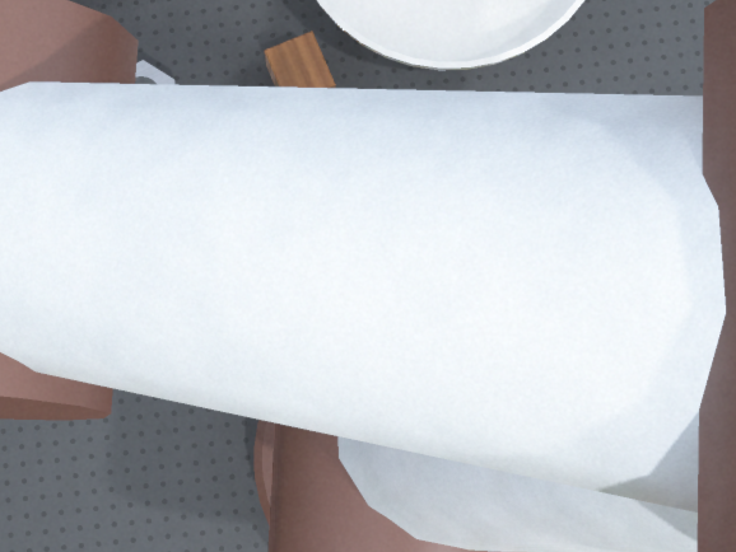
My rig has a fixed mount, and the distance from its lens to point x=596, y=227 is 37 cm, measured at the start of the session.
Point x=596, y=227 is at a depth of 37 cm.
